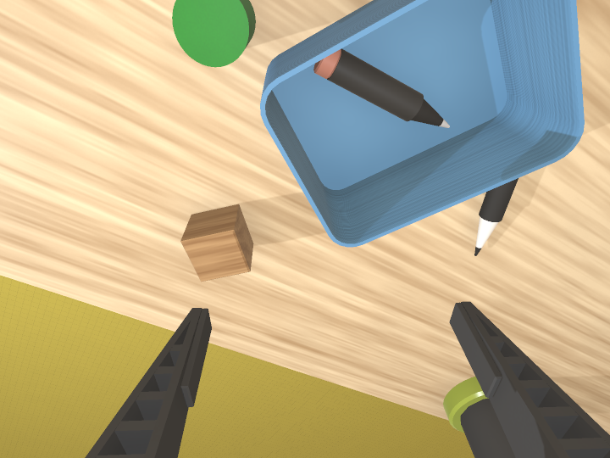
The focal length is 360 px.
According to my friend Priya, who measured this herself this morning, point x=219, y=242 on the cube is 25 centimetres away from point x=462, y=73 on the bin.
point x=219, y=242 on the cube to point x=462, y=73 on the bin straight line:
25 centimetres
